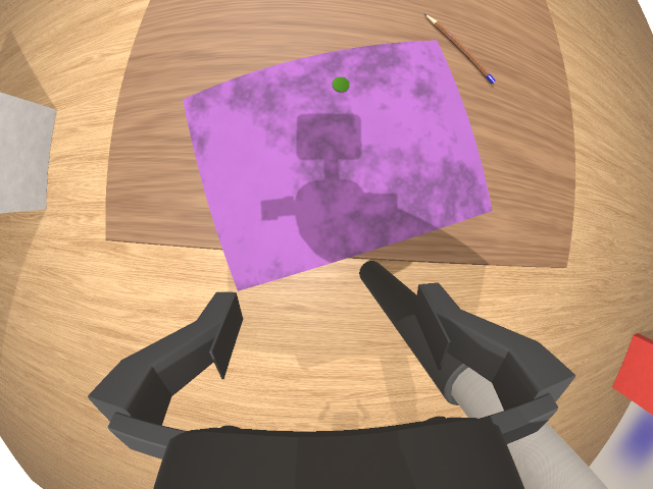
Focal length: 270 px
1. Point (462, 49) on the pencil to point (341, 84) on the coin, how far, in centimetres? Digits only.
18.3
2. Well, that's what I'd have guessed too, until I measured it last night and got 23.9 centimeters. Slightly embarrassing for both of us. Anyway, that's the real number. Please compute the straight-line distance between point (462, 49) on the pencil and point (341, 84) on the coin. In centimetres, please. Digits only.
23.9
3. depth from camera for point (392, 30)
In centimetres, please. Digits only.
34.8
